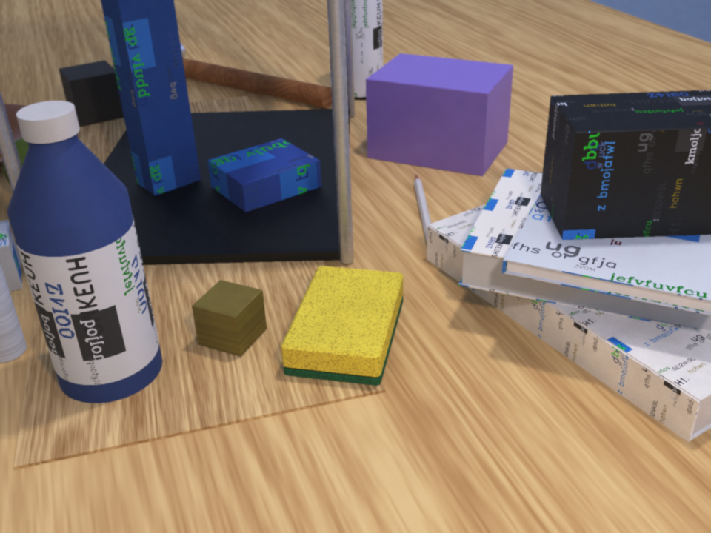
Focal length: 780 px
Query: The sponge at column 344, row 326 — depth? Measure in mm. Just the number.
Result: 507
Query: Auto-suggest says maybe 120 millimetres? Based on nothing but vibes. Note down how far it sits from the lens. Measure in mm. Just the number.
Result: 507
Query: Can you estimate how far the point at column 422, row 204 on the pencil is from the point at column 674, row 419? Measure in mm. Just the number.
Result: 307
